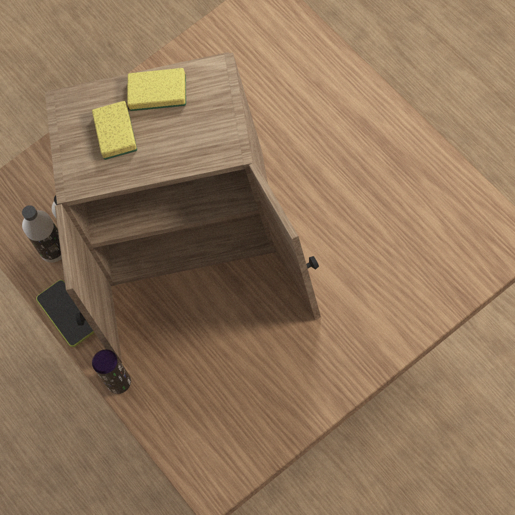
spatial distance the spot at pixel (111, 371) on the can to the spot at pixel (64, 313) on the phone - 0.26 m
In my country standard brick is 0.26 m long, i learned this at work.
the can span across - 0.05 m
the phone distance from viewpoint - 3.13 m
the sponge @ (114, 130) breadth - 0.07 m
